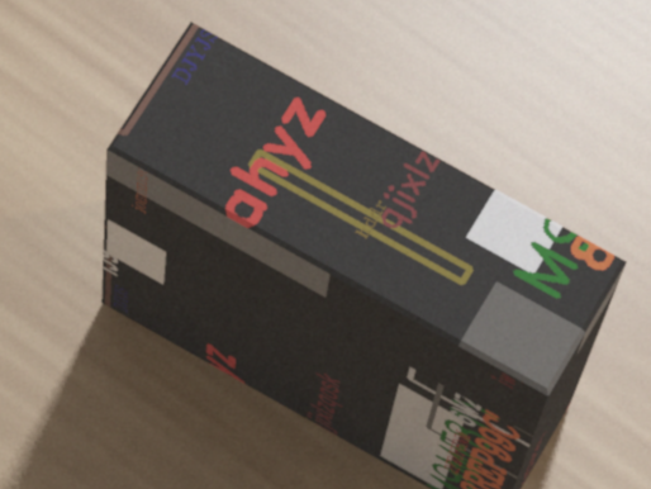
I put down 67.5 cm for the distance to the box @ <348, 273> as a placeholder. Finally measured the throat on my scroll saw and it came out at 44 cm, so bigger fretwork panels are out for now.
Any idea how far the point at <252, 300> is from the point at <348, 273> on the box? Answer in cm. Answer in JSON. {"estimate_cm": 3.4}
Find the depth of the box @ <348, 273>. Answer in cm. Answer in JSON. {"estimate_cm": 58}
